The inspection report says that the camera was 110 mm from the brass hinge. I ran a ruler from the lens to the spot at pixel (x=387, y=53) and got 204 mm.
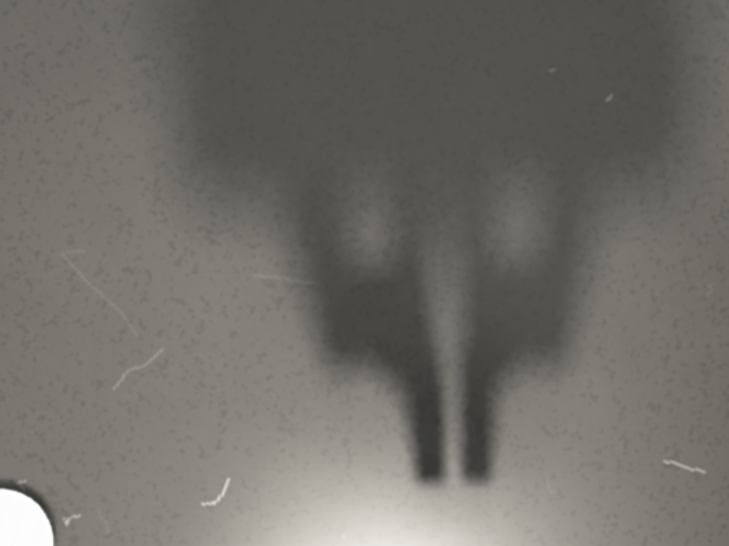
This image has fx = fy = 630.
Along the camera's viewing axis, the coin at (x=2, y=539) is 203 mm out.
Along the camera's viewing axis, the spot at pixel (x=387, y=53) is 204 mm out.
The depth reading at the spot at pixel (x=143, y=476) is 206 mm.
